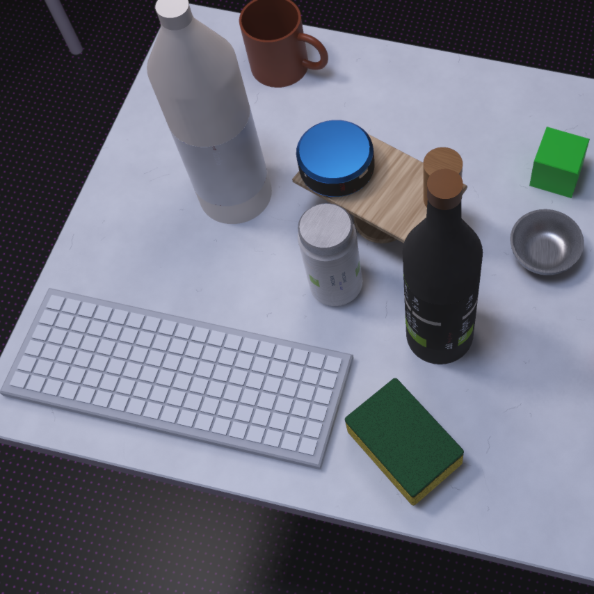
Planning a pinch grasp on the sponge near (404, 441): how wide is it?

7.4 centimeters.

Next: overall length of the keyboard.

35.6 centimeters.

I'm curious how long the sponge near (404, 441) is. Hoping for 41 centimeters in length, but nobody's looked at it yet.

11.3 centimeters.

